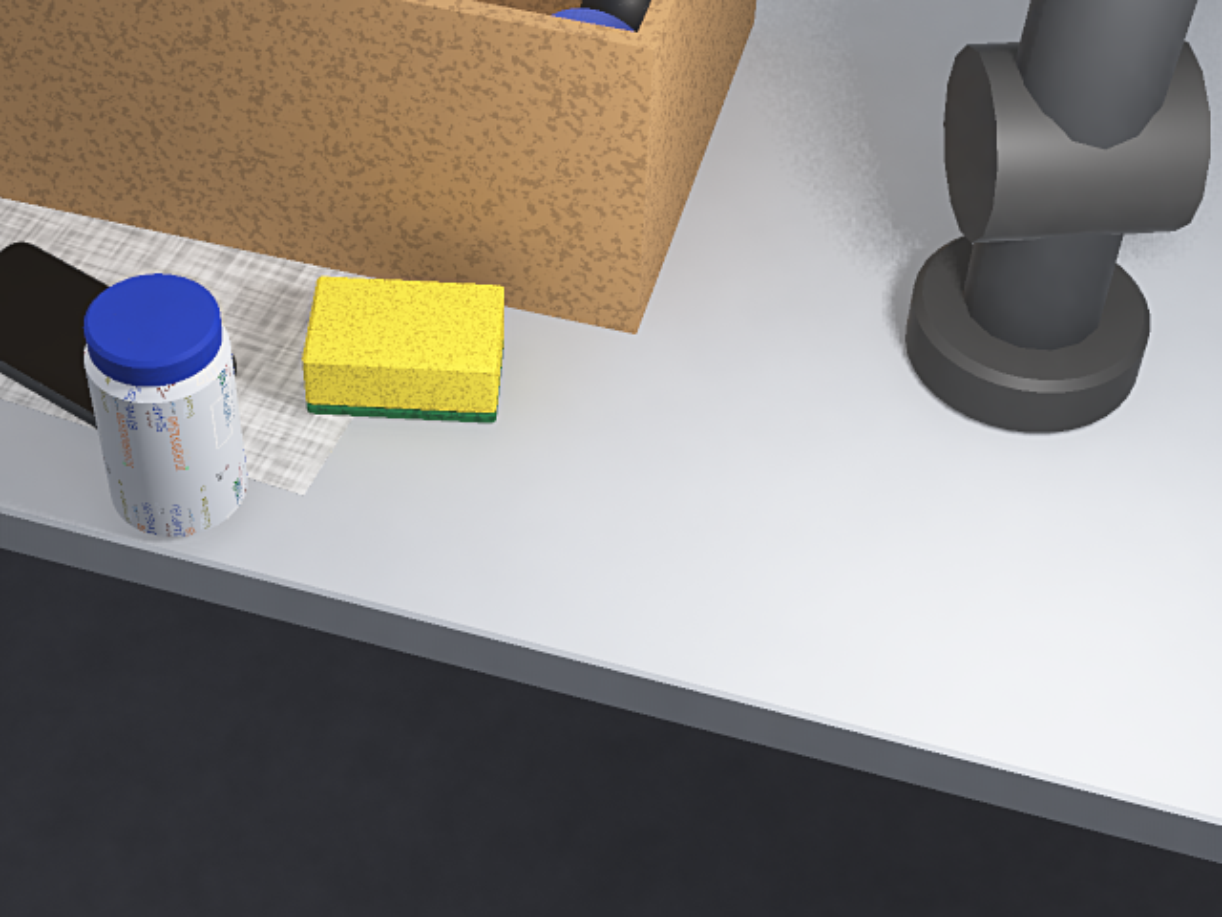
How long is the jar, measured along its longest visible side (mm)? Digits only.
117

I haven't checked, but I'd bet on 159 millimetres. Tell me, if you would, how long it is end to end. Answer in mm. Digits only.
117

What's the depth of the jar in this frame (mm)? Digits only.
905

